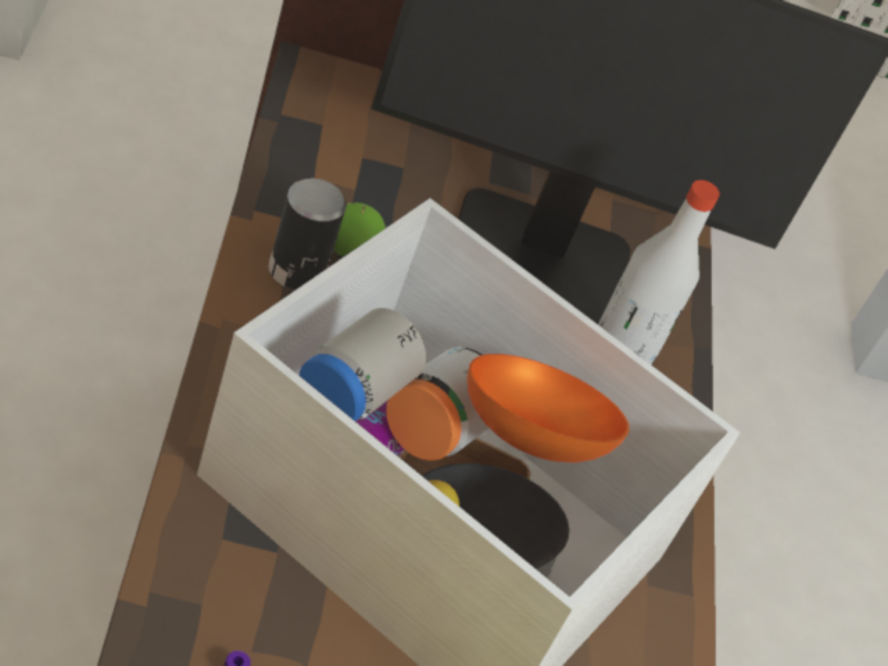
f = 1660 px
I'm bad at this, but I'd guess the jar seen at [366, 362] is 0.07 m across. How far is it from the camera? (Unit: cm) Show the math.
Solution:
Actual size ≈ 7.7 cm
Opposite edges: (341, 331), (392, 396)
Size in the image = √((392 − 341)² + (396 − 331)²) = 83 px
Distance from the camera = focal length × actual size / size in the image = 1660 × 7.7 / 83 = 154.0 cm
